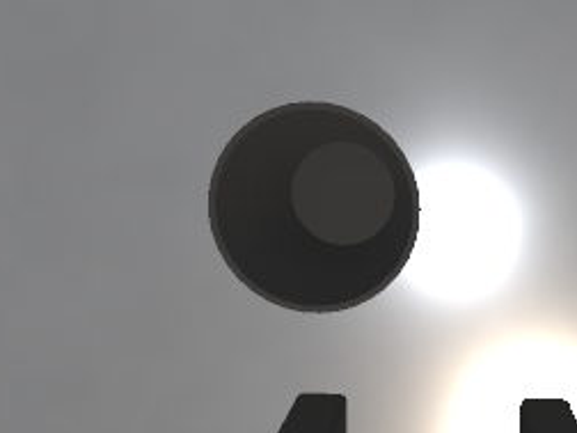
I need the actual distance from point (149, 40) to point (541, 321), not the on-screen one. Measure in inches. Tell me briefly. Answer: About 9.8 inches, straight-line.
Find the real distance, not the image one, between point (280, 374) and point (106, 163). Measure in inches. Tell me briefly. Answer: Straight line: 5.6 inches.
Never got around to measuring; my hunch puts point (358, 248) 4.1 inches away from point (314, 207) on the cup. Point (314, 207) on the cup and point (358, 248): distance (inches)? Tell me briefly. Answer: Around 1.3 inches.
